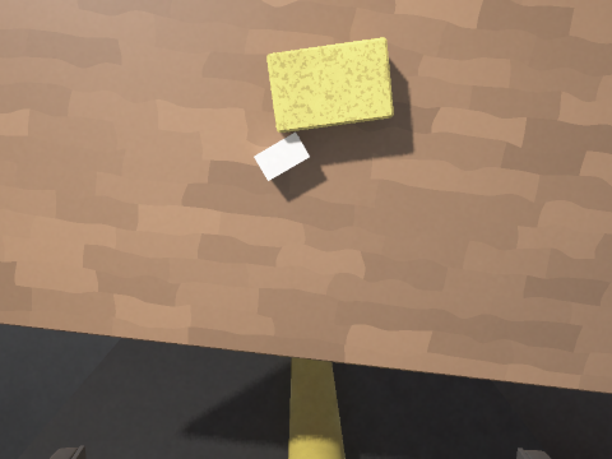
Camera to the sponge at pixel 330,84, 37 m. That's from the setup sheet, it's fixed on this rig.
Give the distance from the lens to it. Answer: 37 m can't be right. It looks like about 37 cm.
